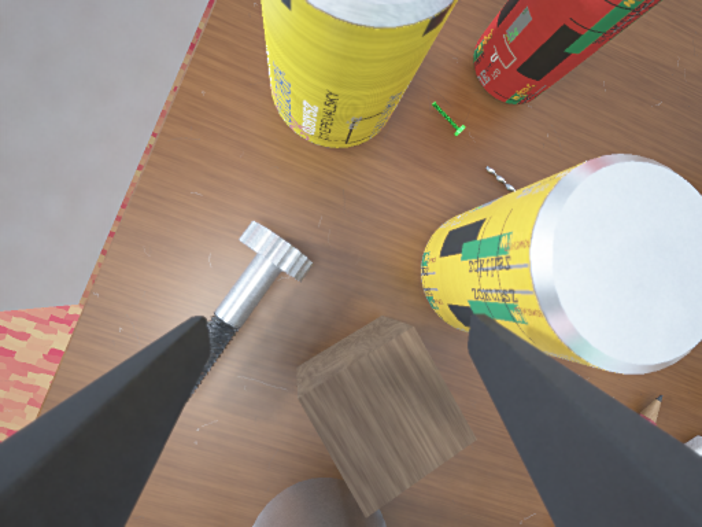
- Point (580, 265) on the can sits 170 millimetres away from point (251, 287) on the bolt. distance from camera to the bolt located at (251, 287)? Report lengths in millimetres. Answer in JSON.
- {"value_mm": 221}
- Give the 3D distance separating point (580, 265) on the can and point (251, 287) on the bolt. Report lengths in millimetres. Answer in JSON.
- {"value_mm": 170}
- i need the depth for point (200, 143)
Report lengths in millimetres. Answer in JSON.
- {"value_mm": 254}
